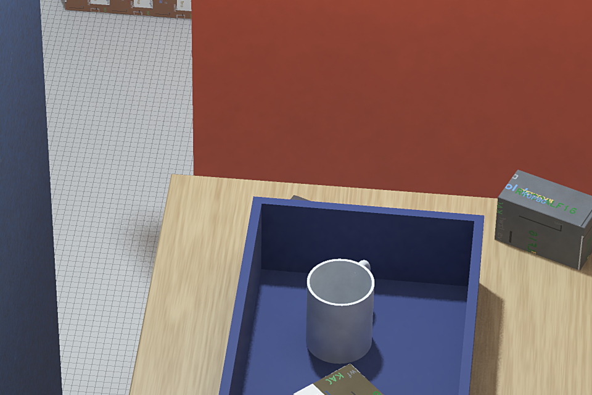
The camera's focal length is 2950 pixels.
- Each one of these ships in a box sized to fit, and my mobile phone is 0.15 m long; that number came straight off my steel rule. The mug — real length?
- around 0.13 m
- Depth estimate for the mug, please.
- around 3.7 m
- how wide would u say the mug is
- around 0.08 m
